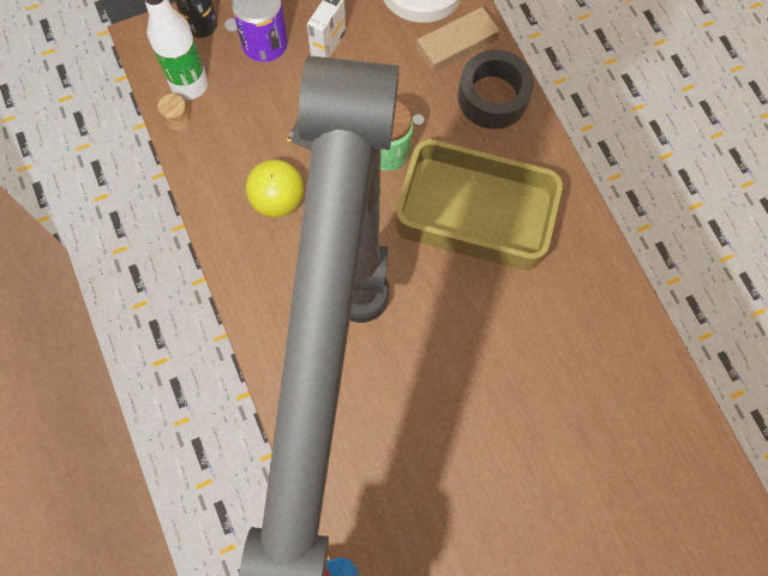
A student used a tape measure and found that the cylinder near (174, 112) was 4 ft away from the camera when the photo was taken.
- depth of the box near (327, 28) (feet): 4
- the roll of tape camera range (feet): 4
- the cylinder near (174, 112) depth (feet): 4
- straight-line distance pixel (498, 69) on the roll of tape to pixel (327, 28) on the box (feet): 1
